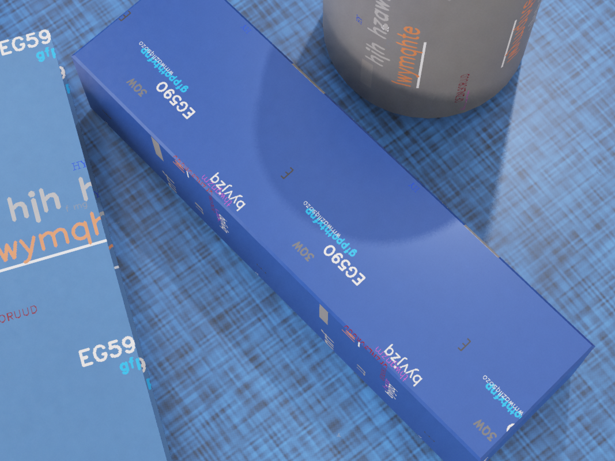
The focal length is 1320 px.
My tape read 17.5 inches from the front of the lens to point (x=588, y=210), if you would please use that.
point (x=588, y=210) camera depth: 17.5 inches.
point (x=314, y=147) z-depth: 16.1 inches.
